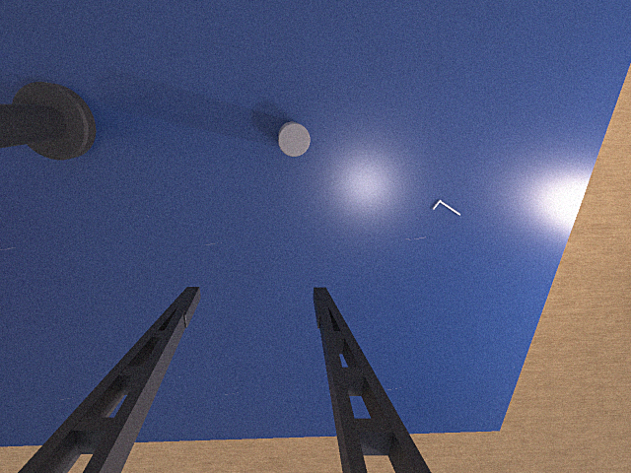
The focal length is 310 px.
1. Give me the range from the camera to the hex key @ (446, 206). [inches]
18.3 inches.
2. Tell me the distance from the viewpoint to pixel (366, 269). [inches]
19.3 inches.
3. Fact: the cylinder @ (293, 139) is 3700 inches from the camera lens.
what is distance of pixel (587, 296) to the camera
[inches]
64.7 inches.
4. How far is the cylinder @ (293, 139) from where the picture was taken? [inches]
Roughly 13.3 inches. The 3700 inches figure must have the wrong number or unit.
